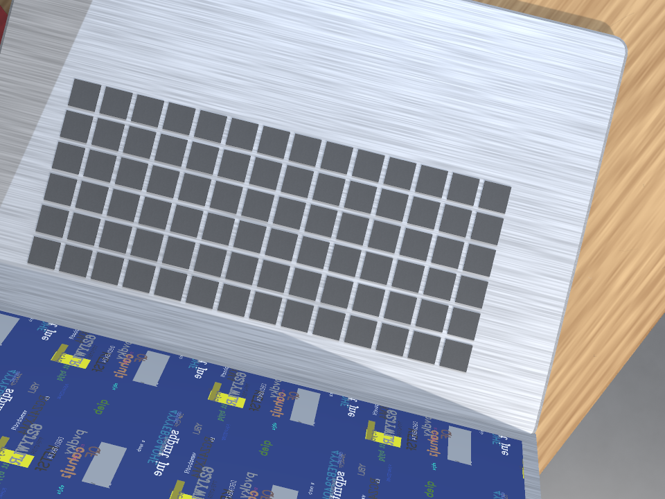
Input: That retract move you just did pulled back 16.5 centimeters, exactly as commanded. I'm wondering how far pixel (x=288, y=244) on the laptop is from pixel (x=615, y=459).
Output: My estimate is 82.4 centimeters.
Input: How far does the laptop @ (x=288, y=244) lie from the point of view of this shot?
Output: Its depth is about 65.5 centimeters.
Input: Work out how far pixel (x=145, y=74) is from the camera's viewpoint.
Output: It's about 65.9 centimeters away.
